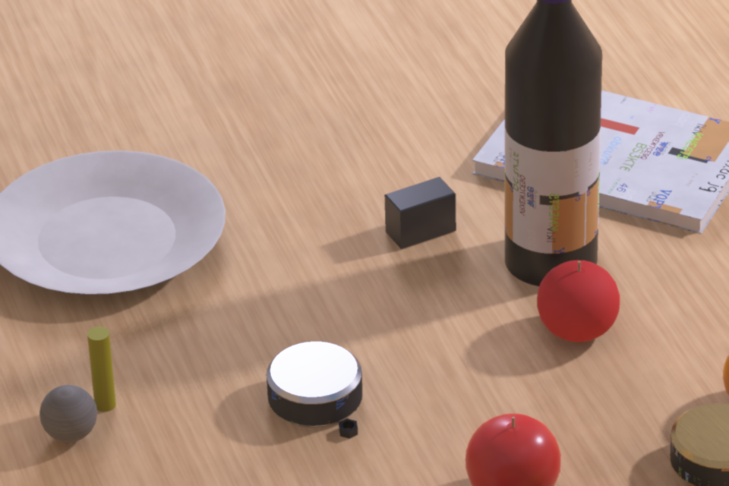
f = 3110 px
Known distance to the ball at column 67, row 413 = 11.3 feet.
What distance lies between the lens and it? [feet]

11.3 feet

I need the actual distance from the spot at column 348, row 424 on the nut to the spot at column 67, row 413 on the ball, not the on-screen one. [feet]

1 foot

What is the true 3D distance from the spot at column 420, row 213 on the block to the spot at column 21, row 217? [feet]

1.6 feet

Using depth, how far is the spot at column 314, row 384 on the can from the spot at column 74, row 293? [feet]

1.2 feet

